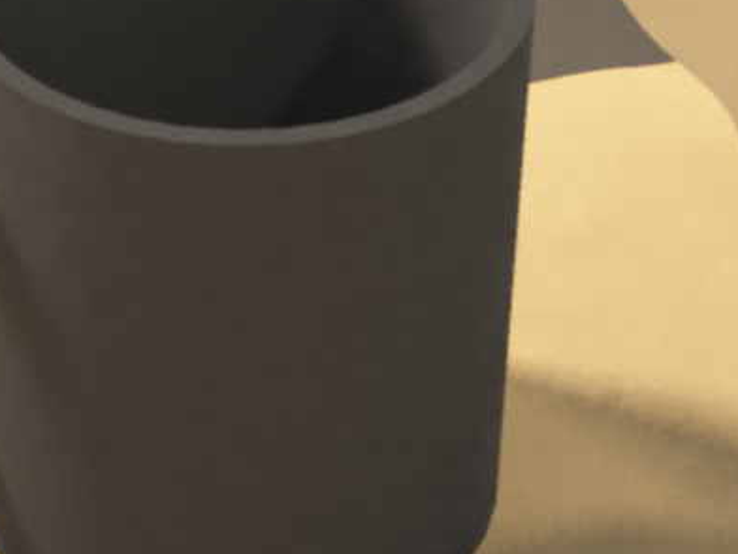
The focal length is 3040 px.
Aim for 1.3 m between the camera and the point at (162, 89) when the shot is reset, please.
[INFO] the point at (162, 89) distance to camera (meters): 0.416
